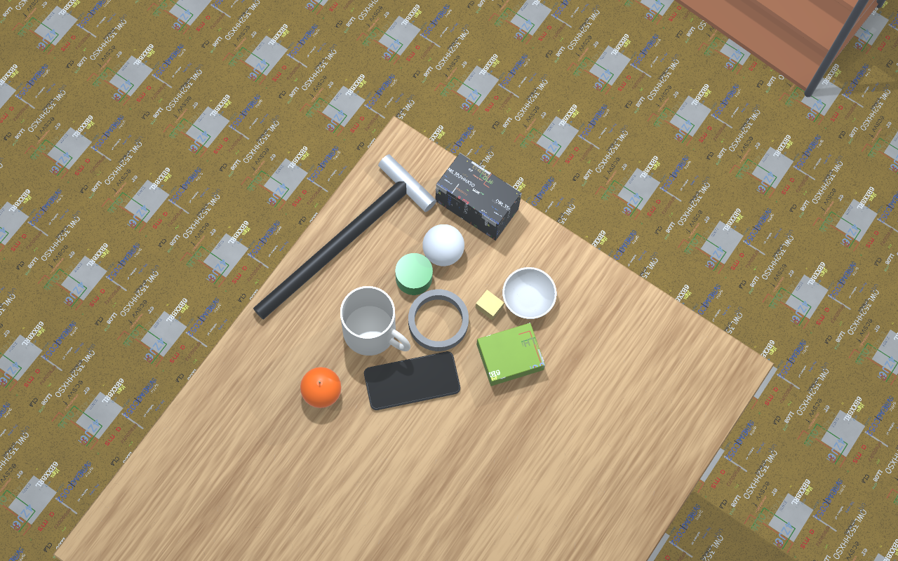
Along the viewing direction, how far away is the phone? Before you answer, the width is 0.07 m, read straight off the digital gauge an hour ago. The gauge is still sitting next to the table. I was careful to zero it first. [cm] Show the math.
Physical span ≈ 7.0 cm (given)
Edge pixels: (407, 359), (416, 402)
Apparent span = √((416 - 407)² + (402 - 359)²) = 44 px
Focal length ≈ 1490 px
Distance from the camera = focal length × physical span / apparent span = 1490 × 7.0 / 44 = 237.0 cm
